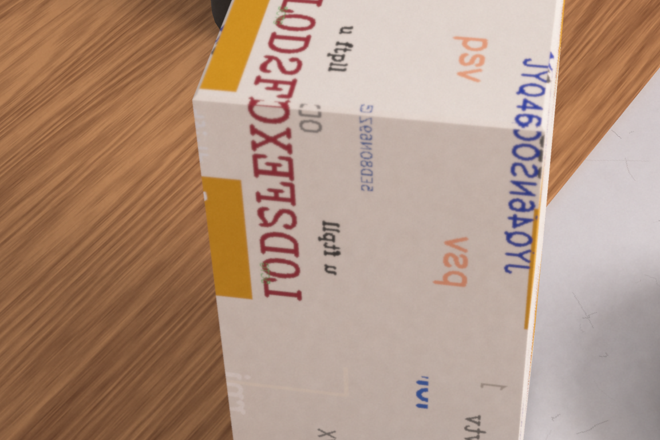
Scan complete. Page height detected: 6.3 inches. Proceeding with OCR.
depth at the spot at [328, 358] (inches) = 12.5
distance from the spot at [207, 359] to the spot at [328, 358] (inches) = 5.6
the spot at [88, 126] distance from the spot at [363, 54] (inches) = 10.7
